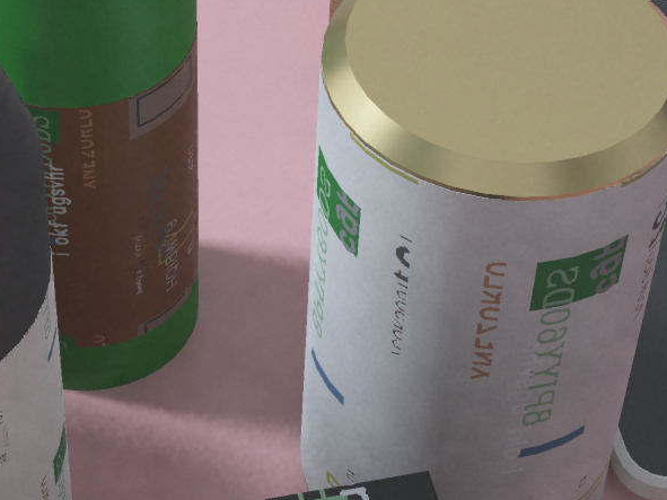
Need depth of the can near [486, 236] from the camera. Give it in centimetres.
34.4cm

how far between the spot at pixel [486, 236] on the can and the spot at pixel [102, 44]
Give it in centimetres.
8.7cm

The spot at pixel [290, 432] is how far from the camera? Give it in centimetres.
44.9cm

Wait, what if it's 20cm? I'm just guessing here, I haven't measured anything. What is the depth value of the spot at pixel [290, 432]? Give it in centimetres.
44.9cm

